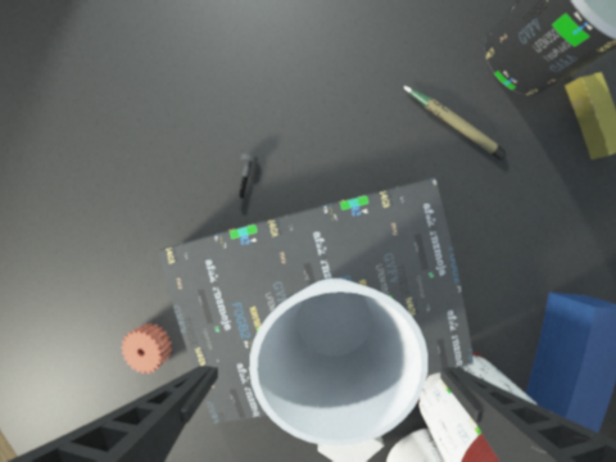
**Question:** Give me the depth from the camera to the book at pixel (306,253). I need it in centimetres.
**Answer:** 23.2 centimeters.

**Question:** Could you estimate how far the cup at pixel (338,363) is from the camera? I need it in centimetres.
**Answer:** 21.8 centimeters.

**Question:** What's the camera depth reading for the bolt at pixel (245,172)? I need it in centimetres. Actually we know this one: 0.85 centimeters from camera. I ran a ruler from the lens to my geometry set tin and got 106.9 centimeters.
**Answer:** It looks closer to 25.9 centimeters, so I'd double-check that 0.85 centimeters.

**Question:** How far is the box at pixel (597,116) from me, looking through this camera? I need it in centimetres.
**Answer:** 22.8 centimeters.

